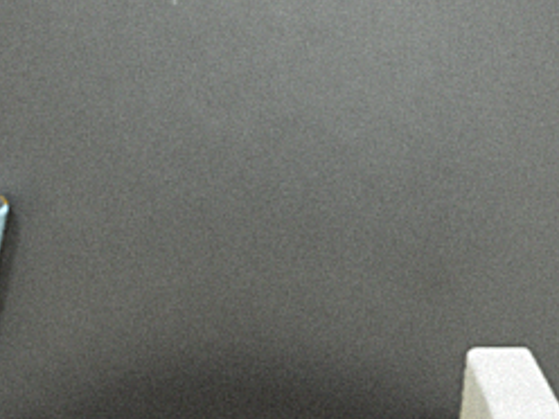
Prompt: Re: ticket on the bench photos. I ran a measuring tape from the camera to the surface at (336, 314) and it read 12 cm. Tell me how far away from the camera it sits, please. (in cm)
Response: 12 cm.

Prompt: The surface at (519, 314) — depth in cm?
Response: 12 cm.

